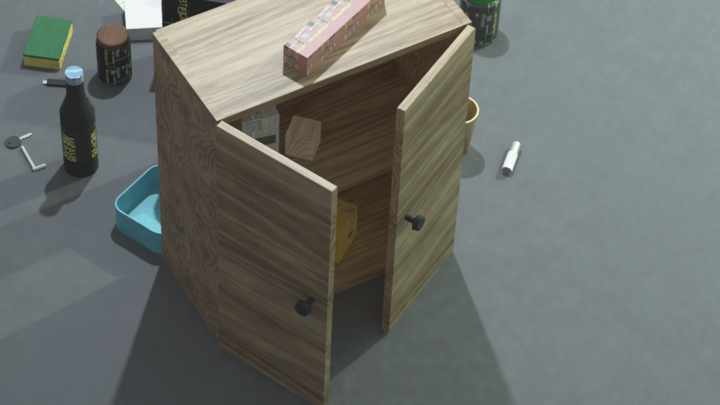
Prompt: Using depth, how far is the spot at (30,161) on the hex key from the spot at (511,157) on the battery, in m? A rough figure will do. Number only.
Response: 0.8

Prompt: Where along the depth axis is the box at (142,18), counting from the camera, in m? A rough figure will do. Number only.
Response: 4.3

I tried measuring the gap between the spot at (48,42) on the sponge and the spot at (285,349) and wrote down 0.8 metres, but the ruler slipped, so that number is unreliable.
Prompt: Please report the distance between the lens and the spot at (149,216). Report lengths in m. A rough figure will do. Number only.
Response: 4

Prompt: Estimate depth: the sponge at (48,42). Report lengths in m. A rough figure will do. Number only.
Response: 4.2

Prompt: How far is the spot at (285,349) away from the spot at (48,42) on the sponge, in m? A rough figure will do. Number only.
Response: 0.9

